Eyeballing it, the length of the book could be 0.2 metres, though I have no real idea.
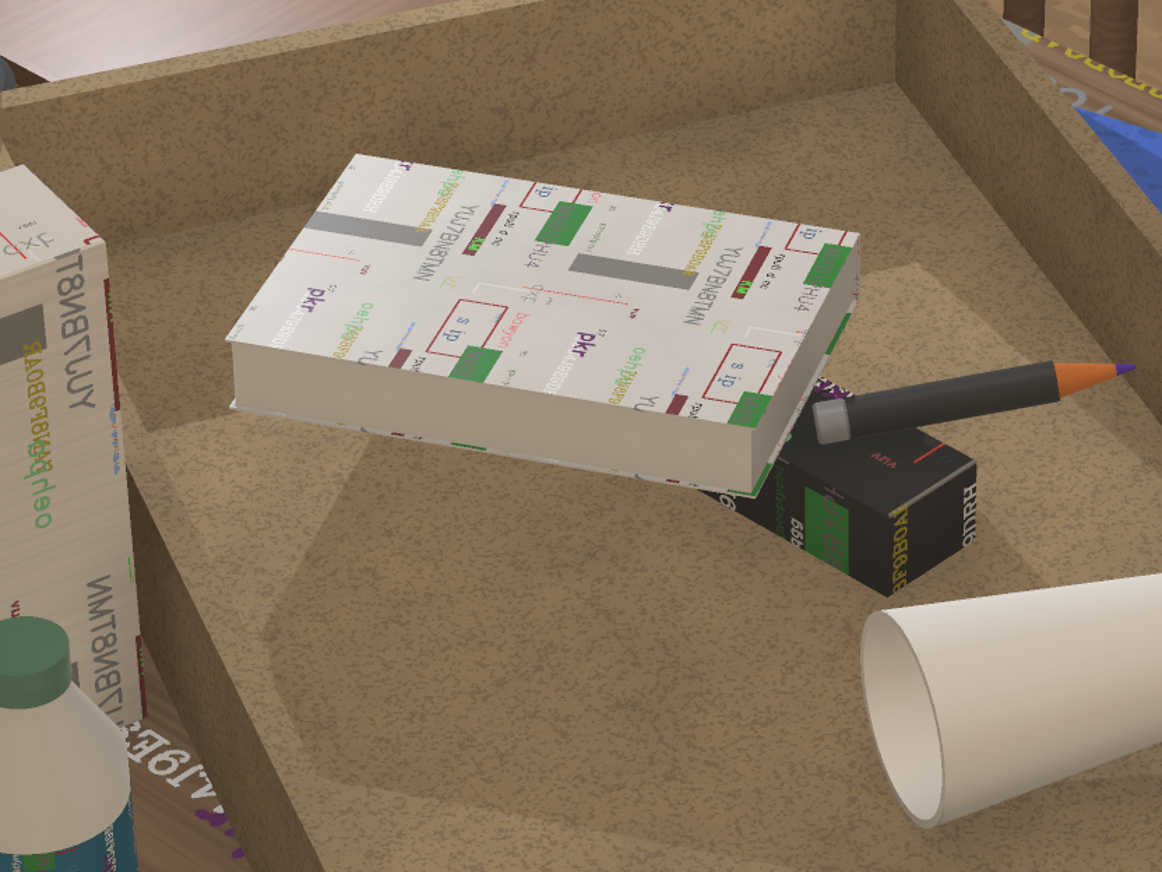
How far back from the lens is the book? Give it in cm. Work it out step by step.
Physical span ≈ 20.5 cm
Opposite edges: (269, 276), (823, 368)
Span in pixels = sqrt((823 - 269)^2 + (368 - 276)^2) = 562 px
Focal length ≈ 5280 px
Depth = focal length * physical span / span in pixels = 5280 * 20.5 / 562 = 192.6 cm
